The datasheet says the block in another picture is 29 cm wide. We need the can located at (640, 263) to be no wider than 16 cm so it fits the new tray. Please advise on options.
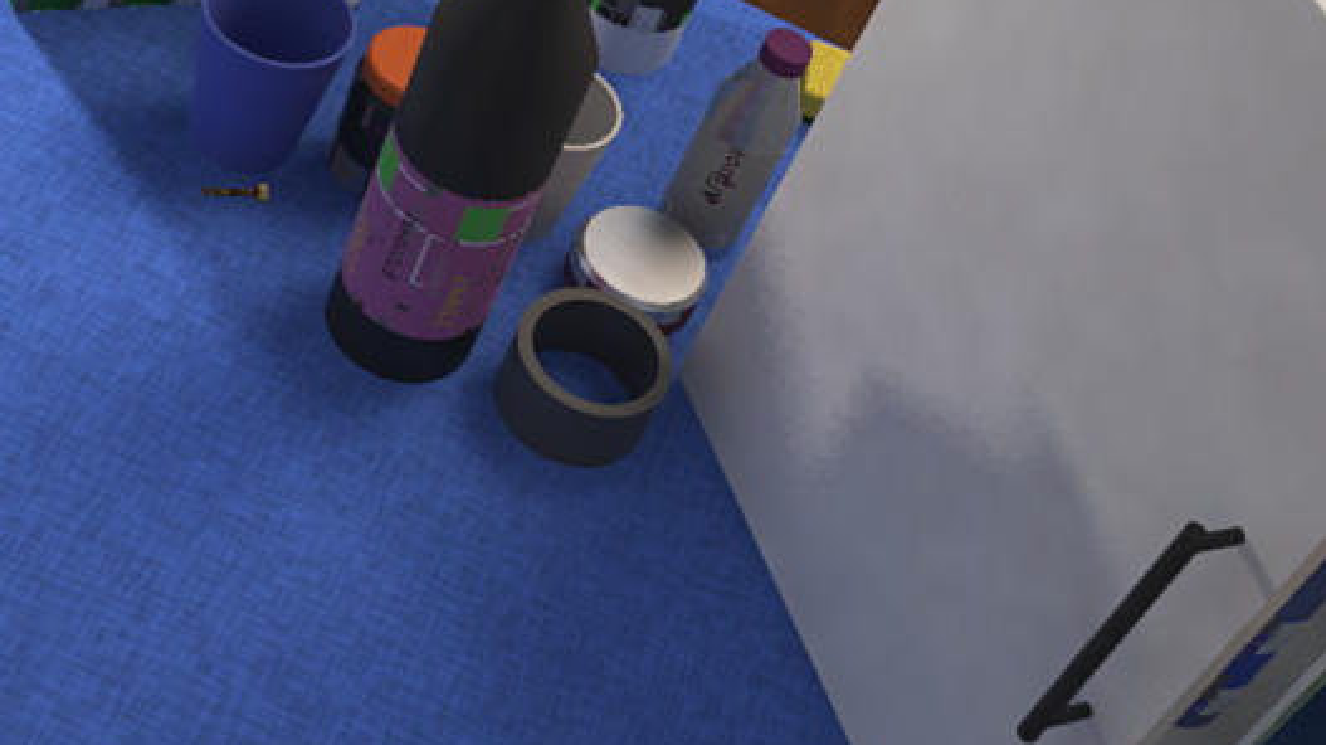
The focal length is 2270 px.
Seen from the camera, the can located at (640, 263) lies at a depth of 136 cm.
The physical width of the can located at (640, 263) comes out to 8 cm.
